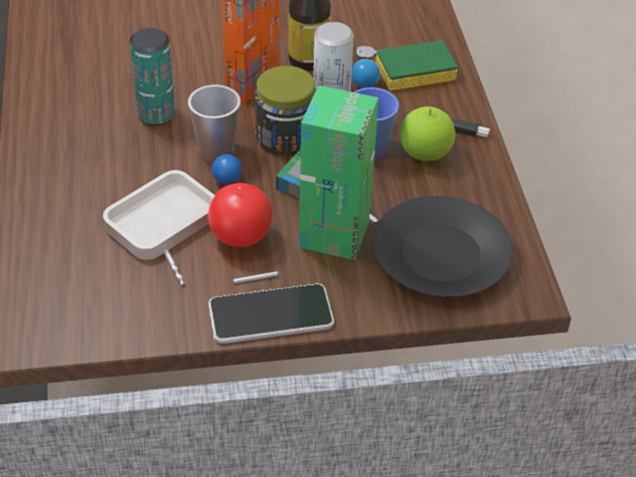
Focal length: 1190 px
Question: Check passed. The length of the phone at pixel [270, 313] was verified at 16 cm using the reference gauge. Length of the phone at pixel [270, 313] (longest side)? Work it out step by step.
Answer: Real size ≈ 16.0 cm (as stated)
So the length is 16.0 cm.
